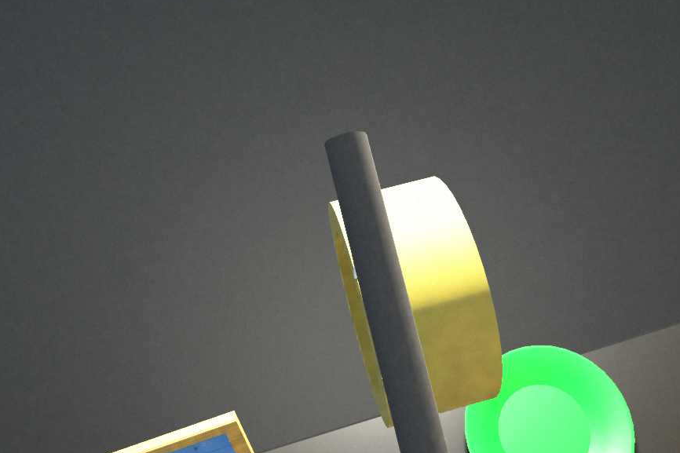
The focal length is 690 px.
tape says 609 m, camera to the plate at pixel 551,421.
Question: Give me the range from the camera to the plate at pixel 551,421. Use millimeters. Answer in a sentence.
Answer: It looks closer to 609 mm, so I'd double-check that 609 m.

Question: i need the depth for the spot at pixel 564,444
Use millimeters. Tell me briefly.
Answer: Looks like 600 mm.

